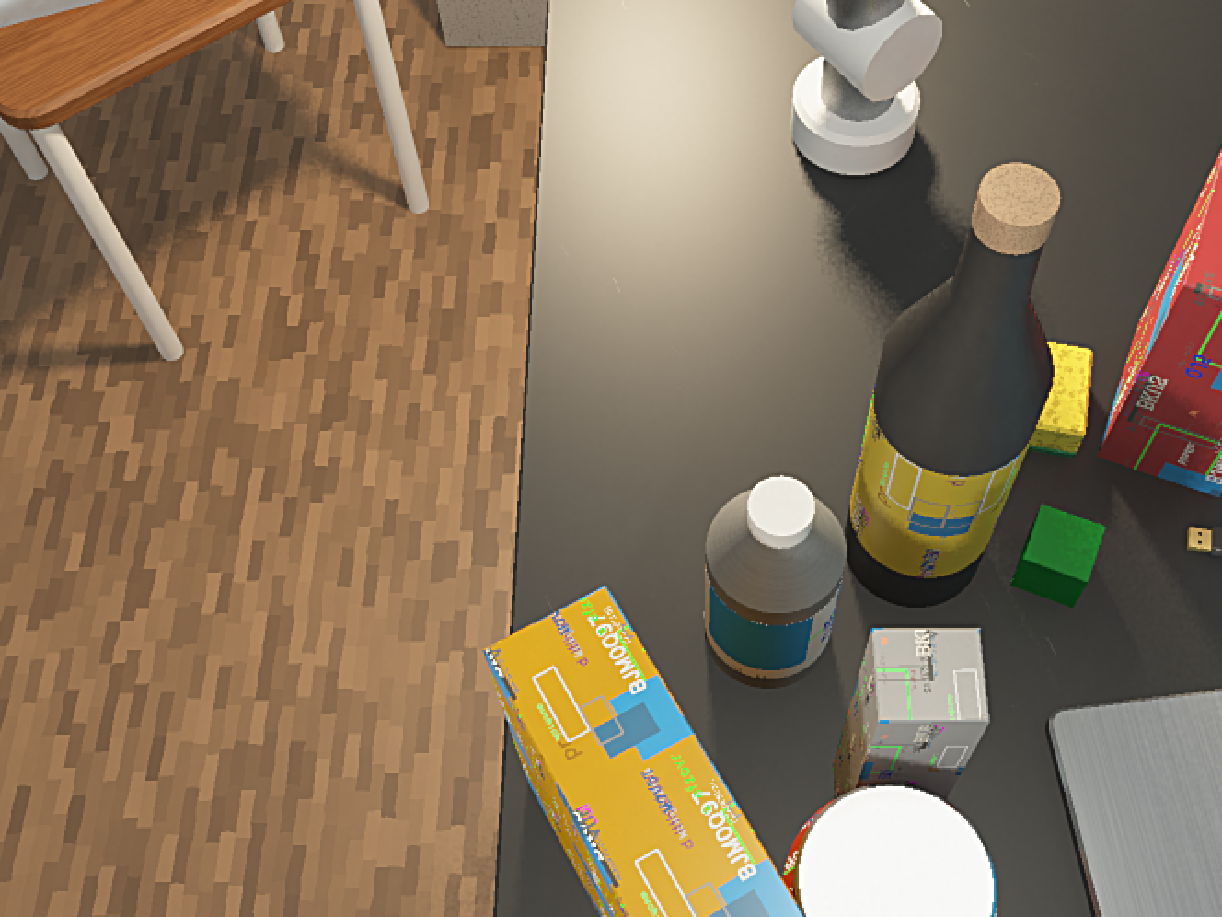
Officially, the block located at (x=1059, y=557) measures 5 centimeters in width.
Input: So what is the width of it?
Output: You said it's 5 centimeters.
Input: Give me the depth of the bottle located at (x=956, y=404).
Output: 85.7 centimeters.
